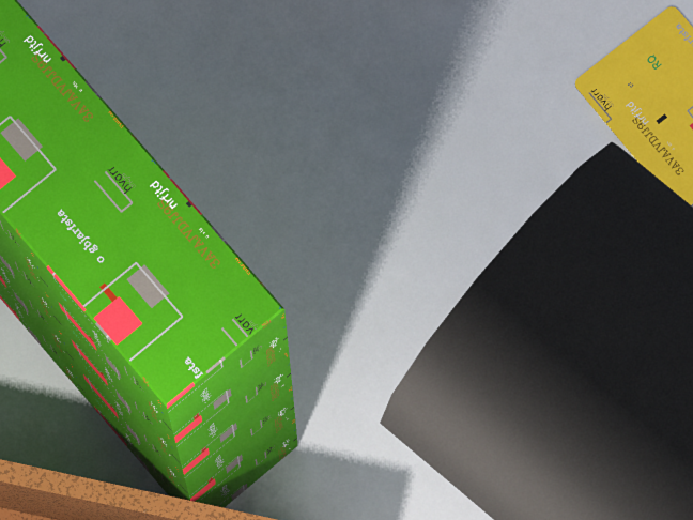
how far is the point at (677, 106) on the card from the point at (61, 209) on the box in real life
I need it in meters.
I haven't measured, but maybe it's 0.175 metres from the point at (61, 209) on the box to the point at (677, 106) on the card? 0.376 metres
